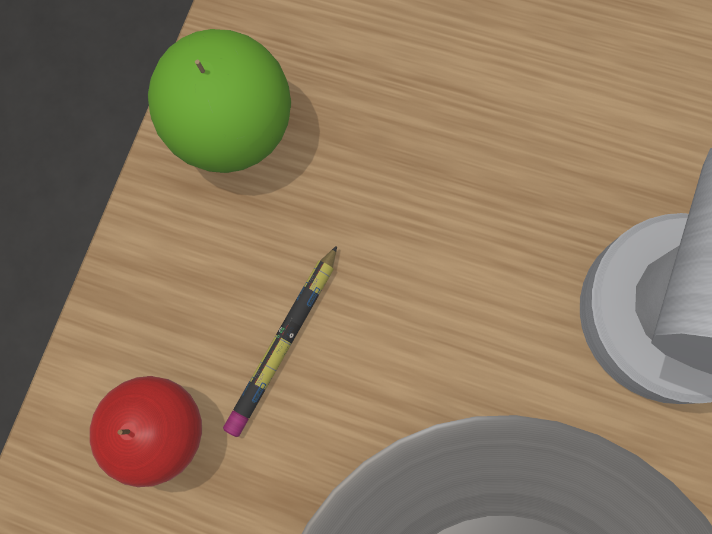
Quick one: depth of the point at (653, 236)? 15 inches.
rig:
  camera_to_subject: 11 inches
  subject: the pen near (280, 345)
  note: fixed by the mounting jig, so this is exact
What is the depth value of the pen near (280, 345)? 11 inches.
